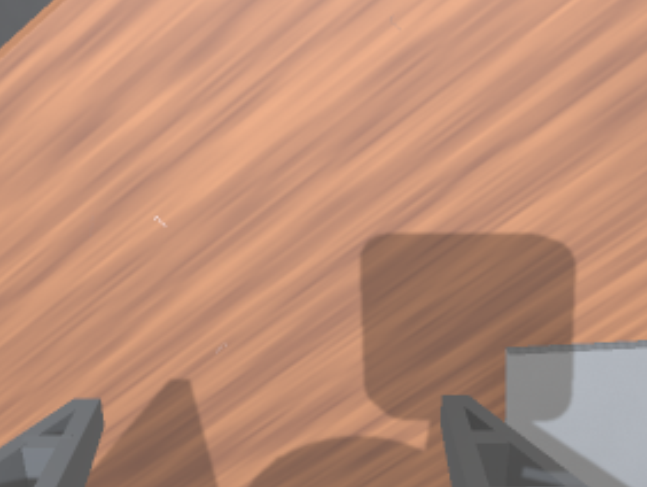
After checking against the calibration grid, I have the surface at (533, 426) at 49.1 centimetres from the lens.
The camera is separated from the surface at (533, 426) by 49.1 centimetres.
